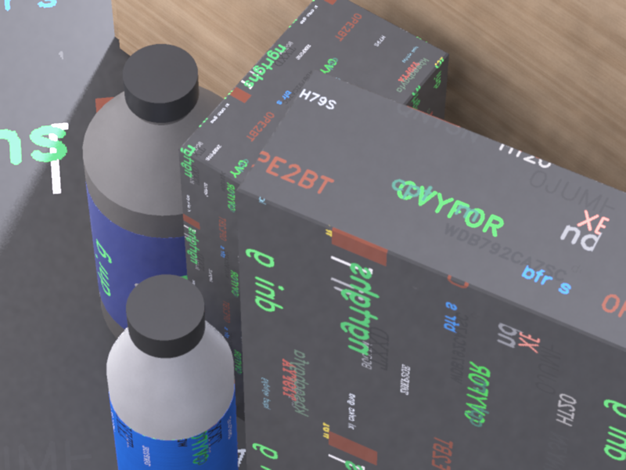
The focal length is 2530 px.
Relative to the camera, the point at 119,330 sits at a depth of 111.6 centimeters.
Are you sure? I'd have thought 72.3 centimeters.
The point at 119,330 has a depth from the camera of 111.6 centimeters.
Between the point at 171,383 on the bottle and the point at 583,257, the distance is 23.2 centimeters.
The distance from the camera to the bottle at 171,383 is 97.6 centimeters.
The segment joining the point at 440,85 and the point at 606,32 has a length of 9.5 centimeters.
